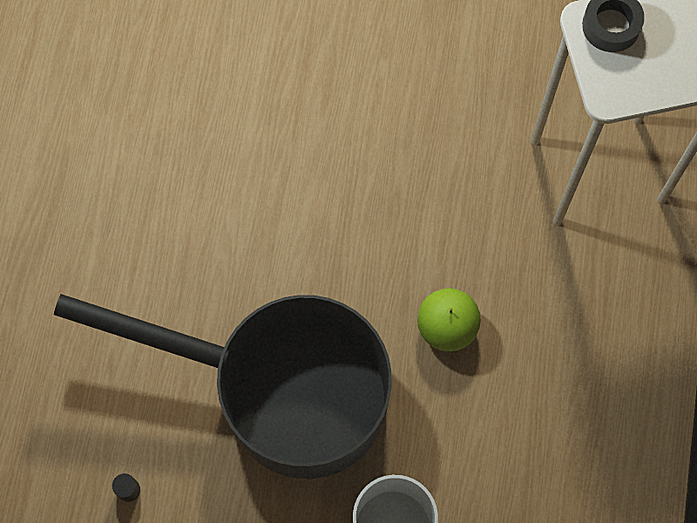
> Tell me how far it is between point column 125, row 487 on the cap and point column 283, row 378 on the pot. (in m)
0.19 metres
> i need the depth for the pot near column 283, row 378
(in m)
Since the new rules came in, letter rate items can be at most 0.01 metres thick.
1.47 metres
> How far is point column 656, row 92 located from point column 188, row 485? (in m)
0.61 metres
